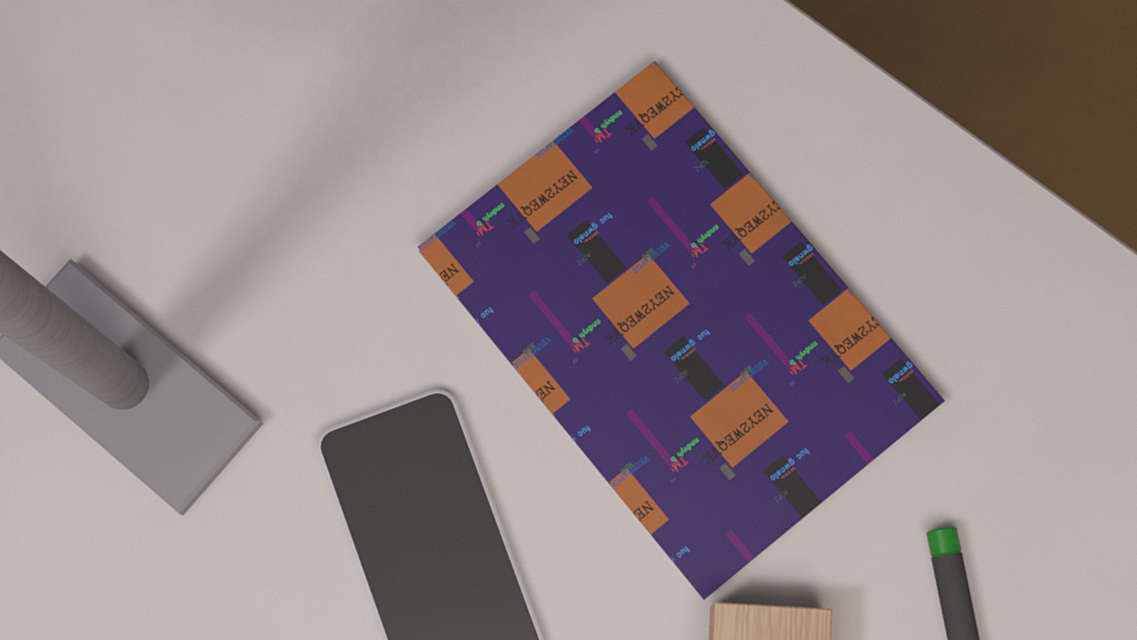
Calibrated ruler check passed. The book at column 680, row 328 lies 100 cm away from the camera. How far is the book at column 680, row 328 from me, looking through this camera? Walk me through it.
Depth = 100.0 cm (given)
No estimate is needed, so the answer is 100.0 cm.
